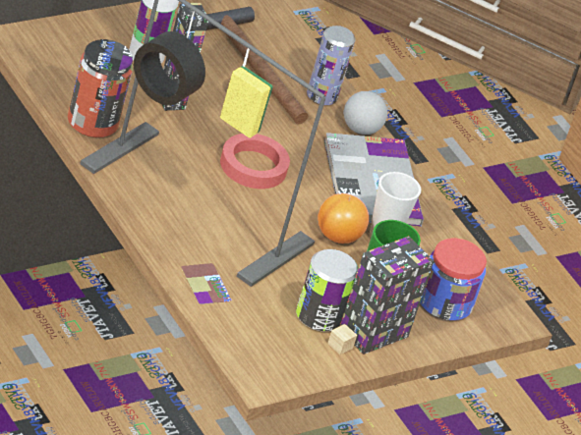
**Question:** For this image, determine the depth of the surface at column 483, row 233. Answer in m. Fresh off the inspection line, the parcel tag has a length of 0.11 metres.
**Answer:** 6.52

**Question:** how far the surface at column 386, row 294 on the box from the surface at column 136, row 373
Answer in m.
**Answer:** 1.13

